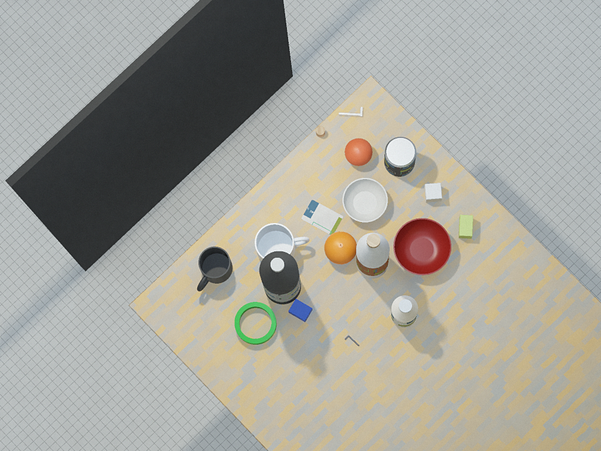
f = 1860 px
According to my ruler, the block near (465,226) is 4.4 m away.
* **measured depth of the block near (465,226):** 4.4 m
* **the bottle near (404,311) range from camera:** 4.3 m
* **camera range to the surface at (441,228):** 4.4 m
